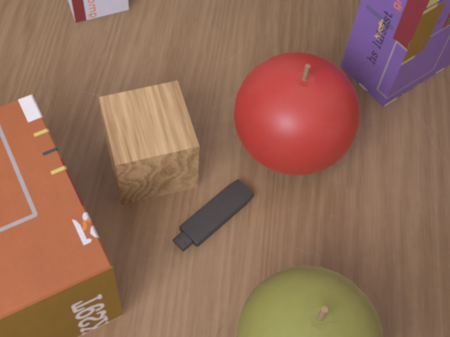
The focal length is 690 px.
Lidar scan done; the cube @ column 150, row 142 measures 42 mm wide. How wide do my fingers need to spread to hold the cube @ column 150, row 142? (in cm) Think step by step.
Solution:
Real size = 4.2 cm, as given
So the width is 4.2 cm.
